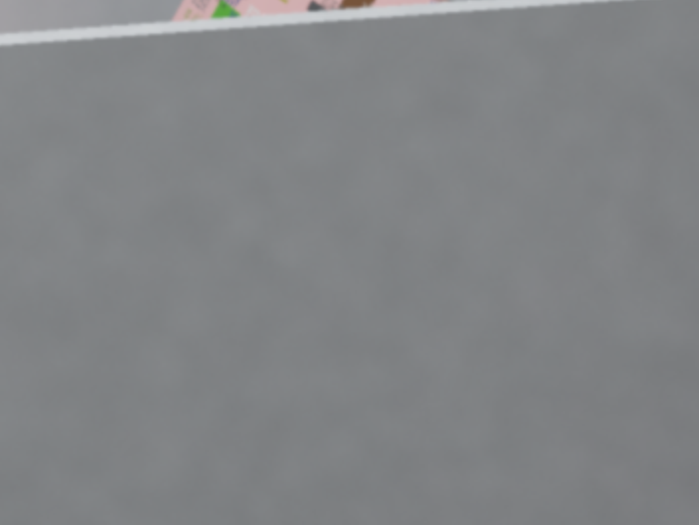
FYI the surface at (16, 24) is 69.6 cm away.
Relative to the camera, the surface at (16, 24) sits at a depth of 69.6 cm.
